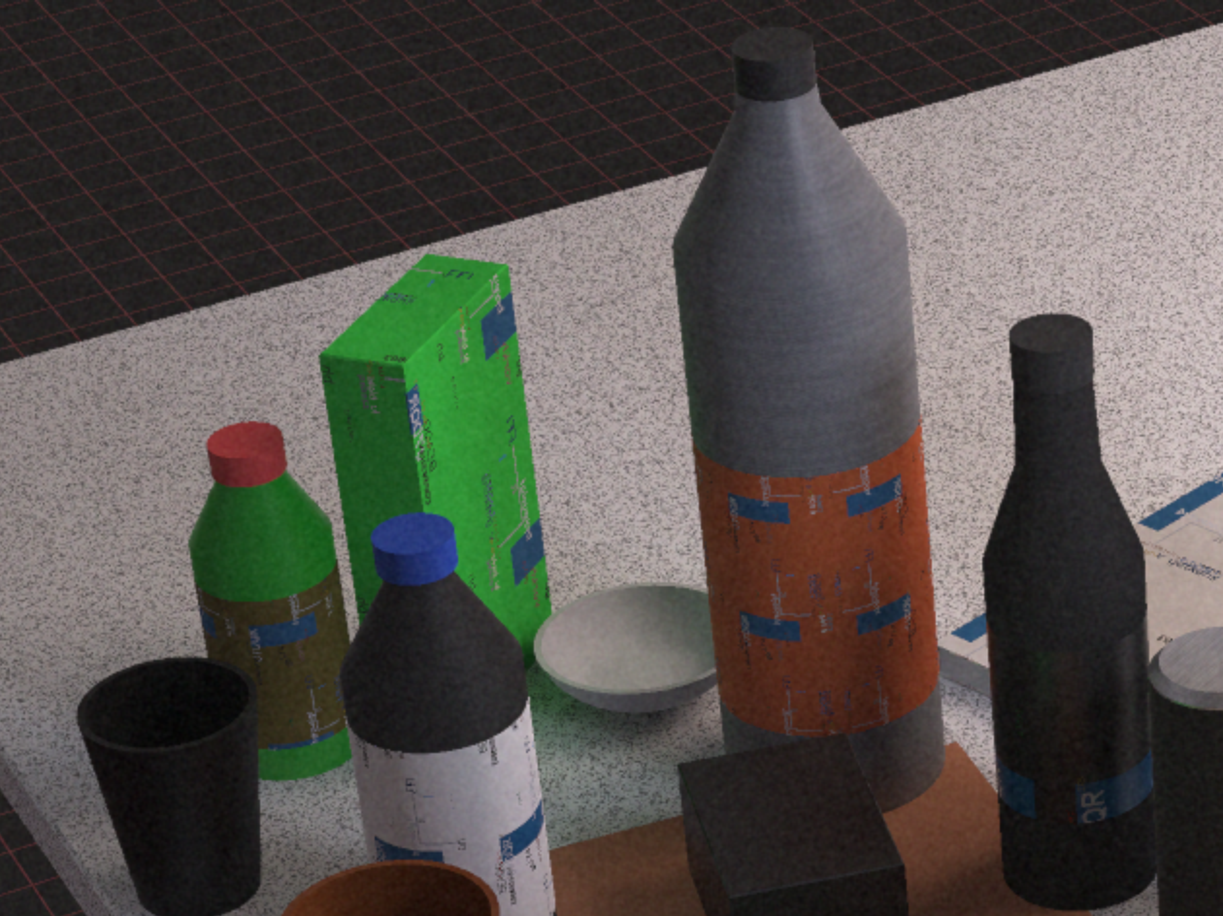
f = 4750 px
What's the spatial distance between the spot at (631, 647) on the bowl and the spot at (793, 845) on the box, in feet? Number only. 0.8
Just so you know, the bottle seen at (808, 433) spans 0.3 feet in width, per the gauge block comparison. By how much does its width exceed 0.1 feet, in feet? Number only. 0.2
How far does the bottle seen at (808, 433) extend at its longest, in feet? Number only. 1
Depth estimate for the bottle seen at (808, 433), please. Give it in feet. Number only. 6.2
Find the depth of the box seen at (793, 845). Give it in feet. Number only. 6.2
